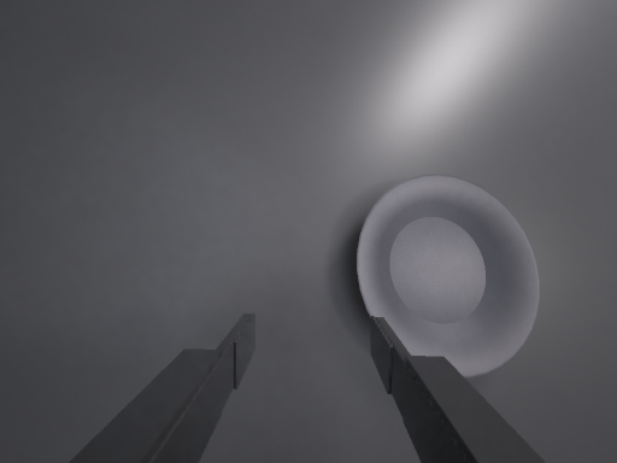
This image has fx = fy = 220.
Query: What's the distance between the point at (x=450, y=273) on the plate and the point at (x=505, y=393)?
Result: roughly 12.8 centimetres
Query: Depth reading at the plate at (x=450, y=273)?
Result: roughly 23.1 centimetres
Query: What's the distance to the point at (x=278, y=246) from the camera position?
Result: roughly 21.4 centimetres
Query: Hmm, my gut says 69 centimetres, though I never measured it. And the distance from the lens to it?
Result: roughly 21.4 centimetres
